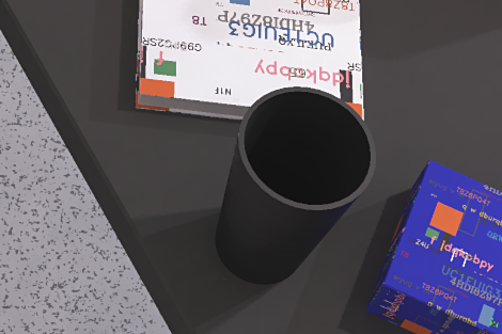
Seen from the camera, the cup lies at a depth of 1019mm.
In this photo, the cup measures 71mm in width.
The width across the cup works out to 71mm.
